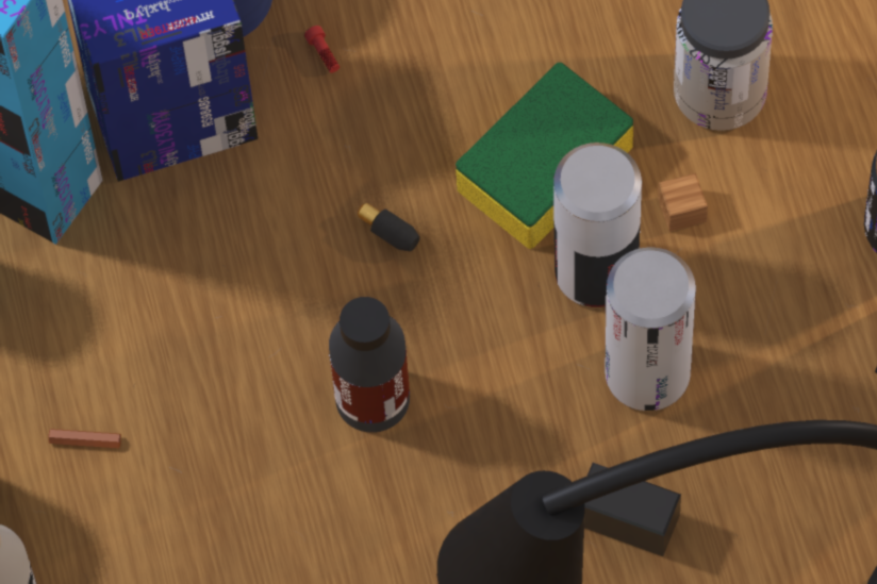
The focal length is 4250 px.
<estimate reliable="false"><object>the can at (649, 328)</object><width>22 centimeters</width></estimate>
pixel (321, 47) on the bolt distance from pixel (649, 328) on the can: 35 centimeters
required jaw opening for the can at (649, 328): 5 centimeters
